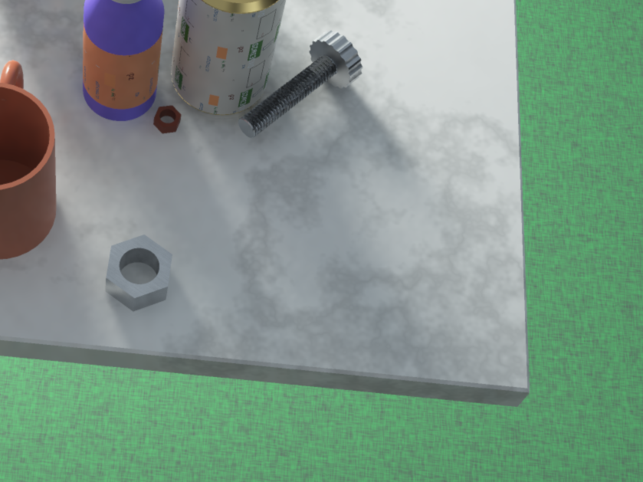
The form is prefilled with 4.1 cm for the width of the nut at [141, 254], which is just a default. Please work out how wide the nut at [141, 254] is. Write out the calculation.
Depth ≈ 84.7 cm
Edges: (107, 268), (168, 277)
Apparent span = √((168 − 107)² + (277 − 268)²) = 62 px
Focal length ≈ 1370 px
True span = depth × apparent span / focal length = 84.7 × 62 / 1370 = 3.8 cm
